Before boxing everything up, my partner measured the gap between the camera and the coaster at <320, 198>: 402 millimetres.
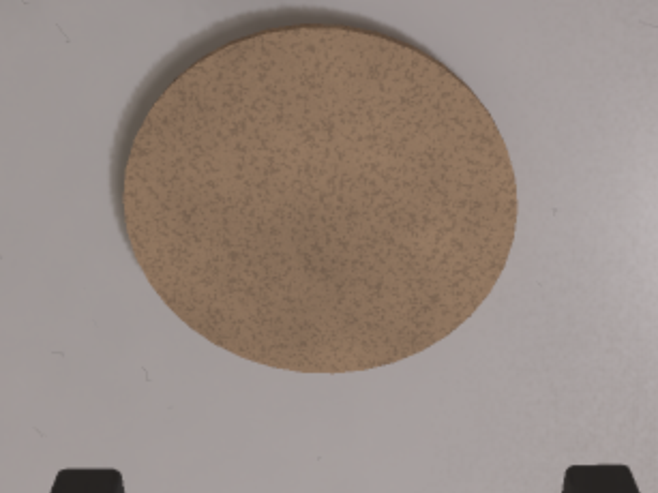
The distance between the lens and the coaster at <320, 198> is 402 millimetres.
